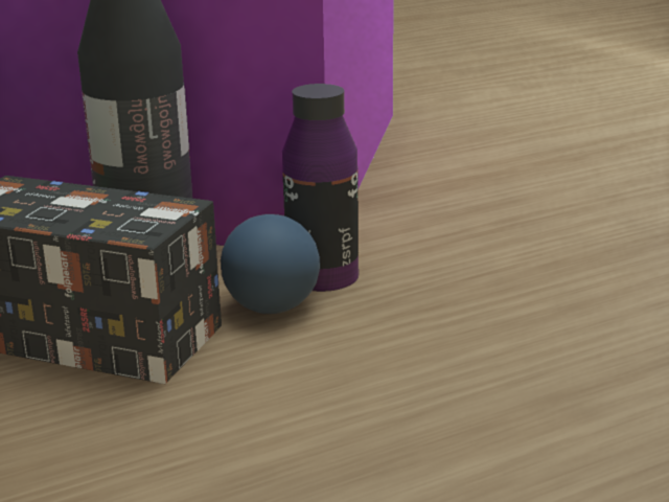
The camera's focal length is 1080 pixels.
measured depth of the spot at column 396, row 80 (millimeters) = 1079
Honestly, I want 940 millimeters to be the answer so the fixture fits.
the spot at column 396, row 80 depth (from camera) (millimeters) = 1079
